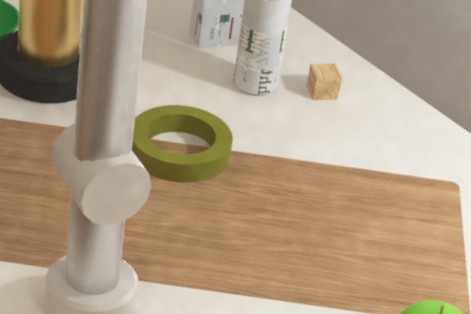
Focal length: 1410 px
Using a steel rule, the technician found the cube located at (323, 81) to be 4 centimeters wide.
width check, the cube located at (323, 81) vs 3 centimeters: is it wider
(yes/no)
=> yes
